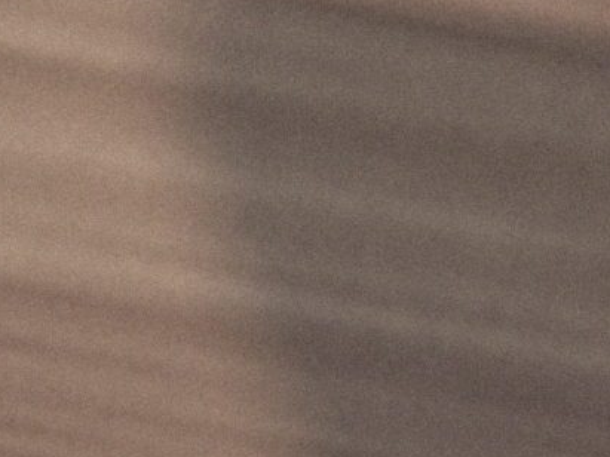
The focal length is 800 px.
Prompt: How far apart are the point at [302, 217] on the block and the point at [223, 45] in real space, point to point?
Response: Roughly 9 millimetres.

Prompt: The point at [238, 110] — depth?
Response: Roughly 36 millimetres.

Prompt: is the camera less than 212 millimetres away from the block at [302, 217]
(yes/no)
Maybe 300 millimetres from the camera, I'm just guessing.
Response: Yes.

